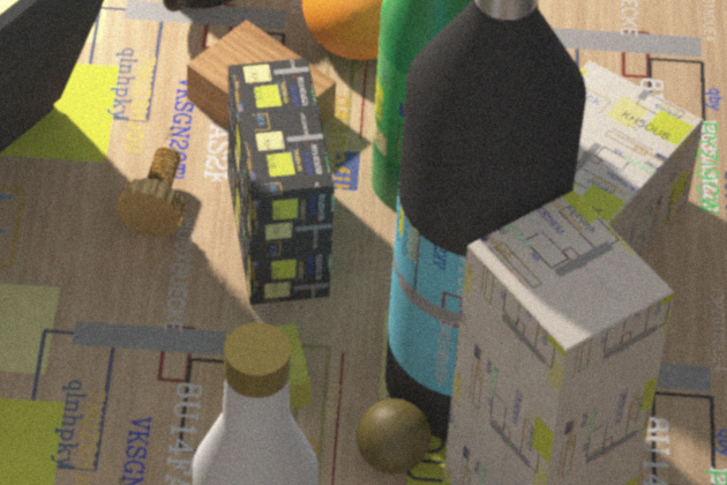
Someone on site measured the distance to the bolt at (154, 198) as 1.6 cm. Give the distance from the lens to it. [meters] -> It looks closer to 1.57 metres, so I'd double-check that 1.6 cm.
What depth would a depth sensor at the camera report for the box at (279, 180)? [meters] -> 1.5 metres from the camera.
